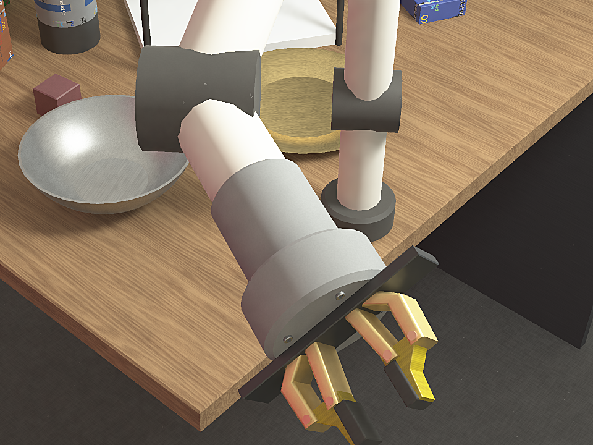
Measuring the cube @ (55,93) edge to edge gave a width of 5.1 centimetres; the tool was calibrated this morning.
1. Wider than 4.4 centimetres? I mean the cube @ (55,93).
Yep.
